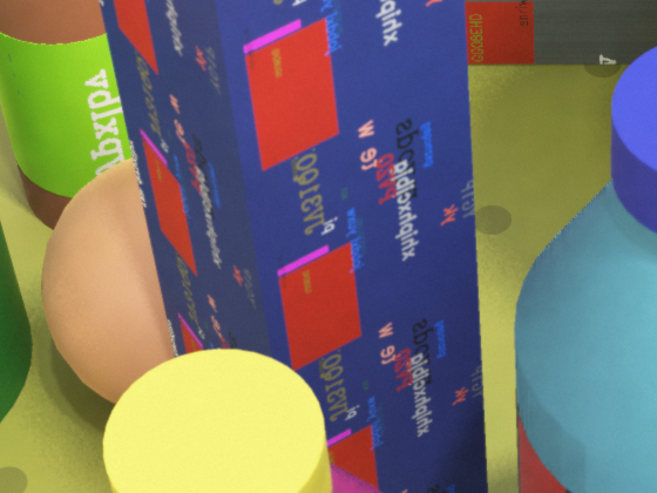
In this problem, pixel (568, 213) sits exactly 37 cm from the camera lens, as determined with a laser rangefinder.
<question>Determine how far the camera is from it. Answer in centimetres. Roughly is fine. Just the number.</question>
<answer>37</answer>
